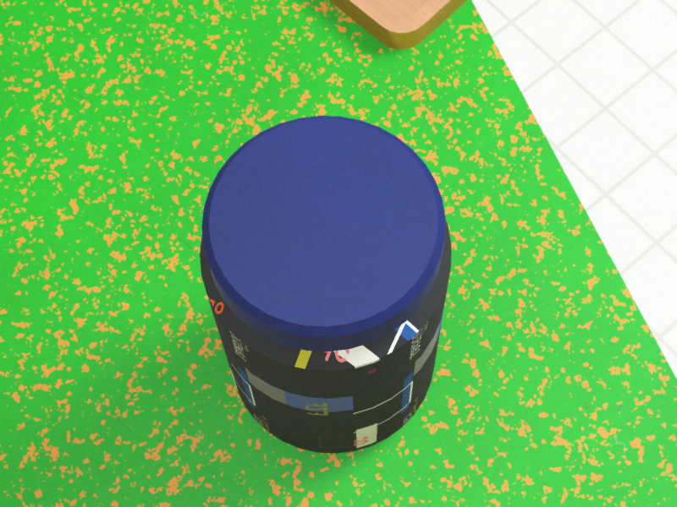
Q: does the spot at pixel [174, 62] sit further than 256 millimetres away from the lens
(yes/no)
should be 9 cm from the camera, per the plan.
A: yes
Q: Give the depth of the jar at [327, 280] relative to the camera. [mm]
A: 311 millimetres
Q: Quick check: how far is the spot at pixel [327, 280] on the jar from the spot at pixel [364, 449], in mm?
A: 113 millimetres
